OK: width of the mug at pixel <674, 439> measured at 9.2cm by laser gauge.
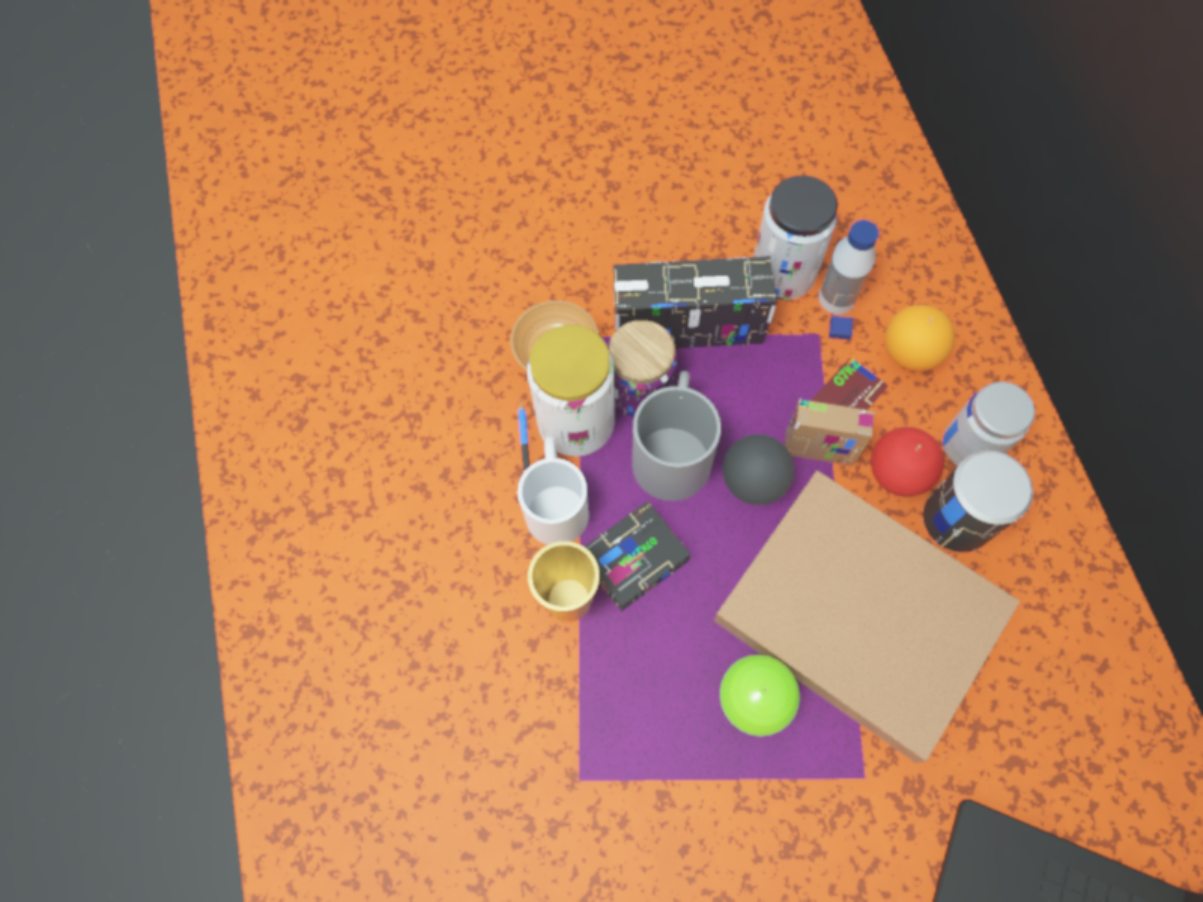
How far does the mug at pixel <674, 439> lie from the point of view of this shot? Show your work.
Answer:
Real size = 9.2 cm, as given
Edges: (633, 434), (717, 437)
Size in pixels = √((717 - 633)² + (437 - 434)²) = 84 px
Focal length ≈ 950 px
Distance = focal length · real size / size in pixels = 950 · 9.2 / 84 = 104.0 cm
